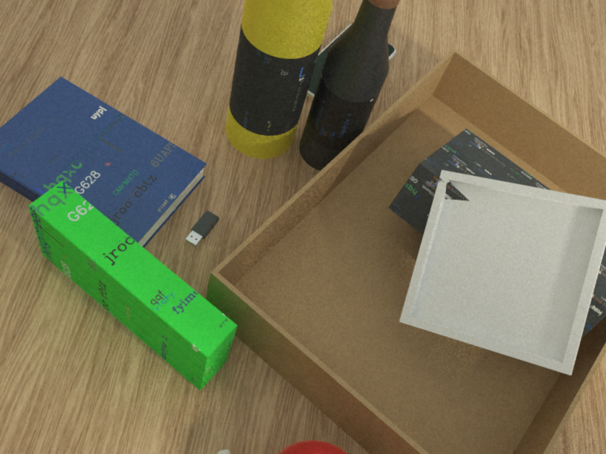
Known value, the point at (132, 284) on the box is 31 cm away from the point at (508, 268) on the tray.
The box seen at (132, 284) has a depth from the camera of 51.7 cm.
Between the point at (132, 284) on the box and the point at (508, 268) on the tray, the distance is 31 cm.
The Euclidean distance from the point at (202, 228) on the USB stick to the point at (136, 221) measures 6.4 cm.
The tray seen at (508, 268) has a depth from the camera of 55.8 cm.
